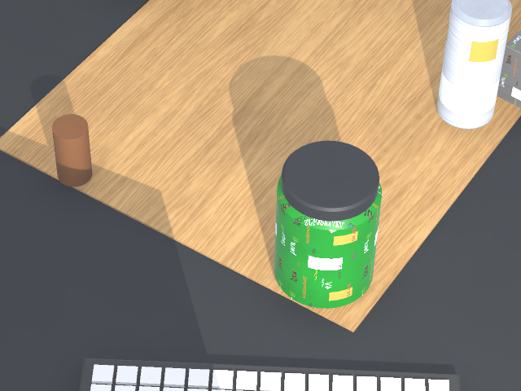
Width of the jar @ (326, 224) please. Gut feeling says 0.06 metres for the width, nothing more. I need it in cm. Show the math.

Depth ~ 124.9 cm
Edges: (276, 222), (378, 226)
Apparent size = sqrt((378 - 276)**2 + (226 - 222)**2) = 102 px
Focal length ~ 1550 px
Actual size = depth * apparent size / focal length = 124.9 * 102 / 1550 = 8.2 cm
